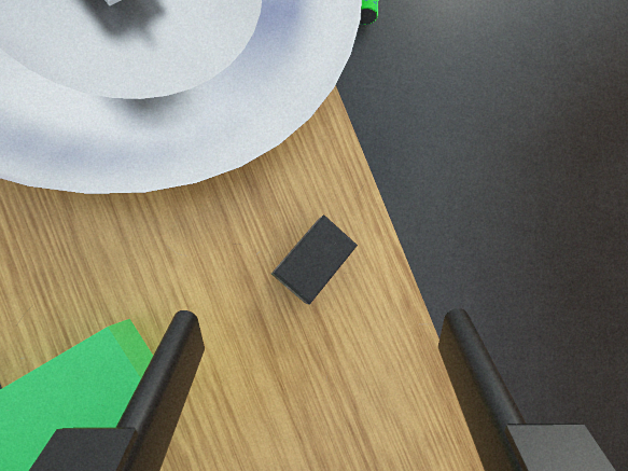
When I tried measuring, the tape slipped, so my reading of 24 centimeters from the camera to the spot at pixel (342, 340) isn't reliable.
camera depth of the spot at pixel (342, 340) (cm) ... 19
